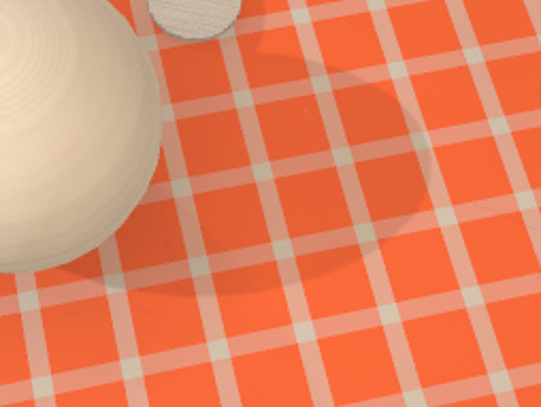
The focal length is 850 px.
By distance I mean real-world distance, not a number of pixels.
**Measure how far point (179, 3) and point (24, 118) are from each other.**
Looks like 9 cm.

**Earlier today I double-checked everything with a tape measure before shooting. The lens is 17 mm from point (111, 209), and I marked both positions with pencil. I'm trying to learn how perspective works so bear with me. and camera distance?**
That 17 mm doesn't fit this picture. I'd estimate 17 cm.

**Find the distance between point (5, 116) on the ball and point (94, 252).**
They're about 6 cm apart.

